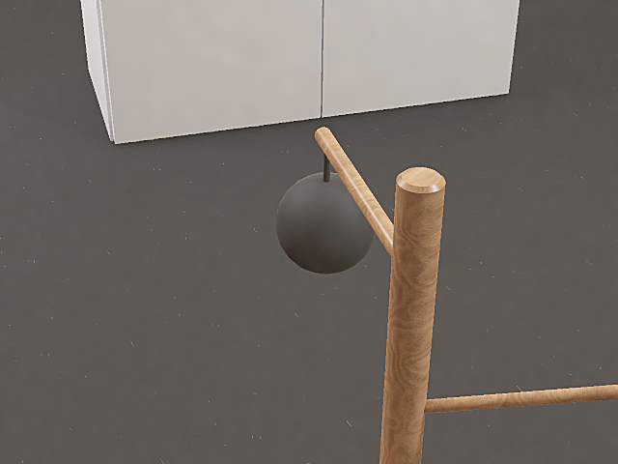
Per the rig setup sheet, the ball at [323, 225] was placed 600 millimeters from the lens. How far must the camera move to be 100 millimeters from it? 500 millimeters
